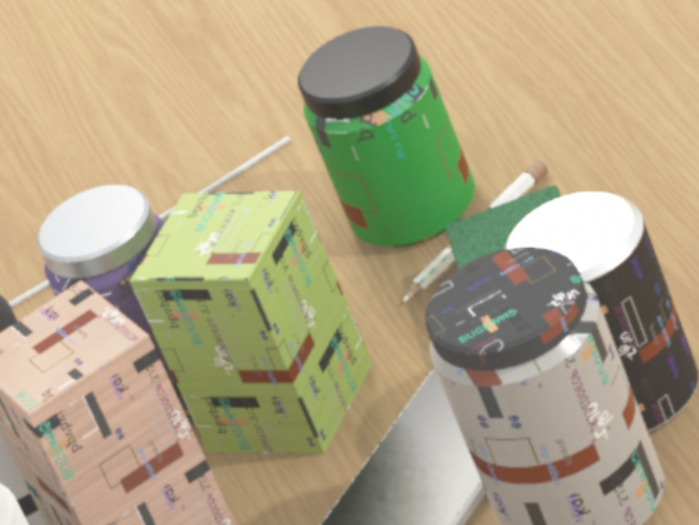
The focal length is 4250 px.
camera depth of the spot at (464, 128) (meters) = 2.44
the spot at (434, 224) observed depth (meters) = 2.35
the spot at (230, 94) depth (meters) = 2.55
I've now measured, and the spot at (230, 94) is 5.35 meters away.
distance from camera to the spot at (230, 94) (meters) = 5.35
